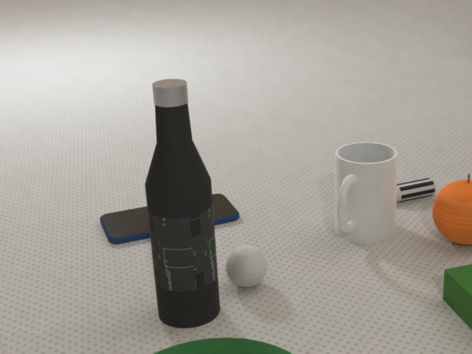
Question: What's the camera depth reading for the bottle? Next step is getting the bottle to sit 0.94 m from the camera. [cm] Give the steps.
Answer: Physical size ≈ 5.9 cm
Opposite edges: (147, 206), (212, 200)
Size in the image = √((212 - 147)² + (206 - 200)²) = 65 px
Focal length ≈ 790 px
Distance = focal length × physical size / size in the image = 790 × 5.9 / 65 = 71.7 cm
